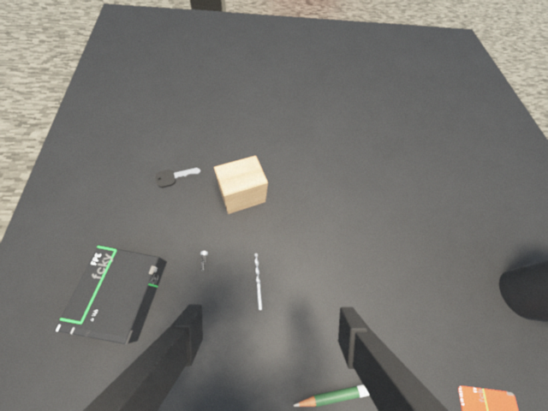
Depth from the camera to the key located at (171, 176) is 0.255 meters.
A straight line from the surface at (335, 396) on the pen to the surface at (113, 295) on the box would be 0.193 meters long.
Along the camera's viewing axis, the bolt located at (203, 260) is 0.219 meters out.
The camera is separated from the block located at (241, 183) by 0.213 meters.
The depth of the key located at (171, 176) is 0.255 meters.
